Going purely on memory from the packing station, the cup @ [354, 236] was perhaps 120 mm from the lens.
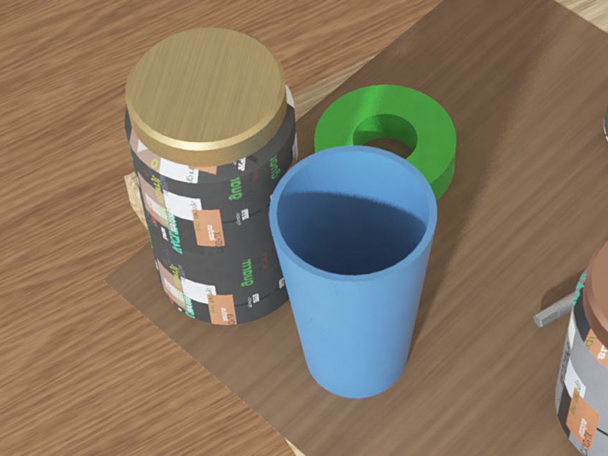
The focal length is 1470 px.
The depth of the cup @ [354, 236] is 644 mm.
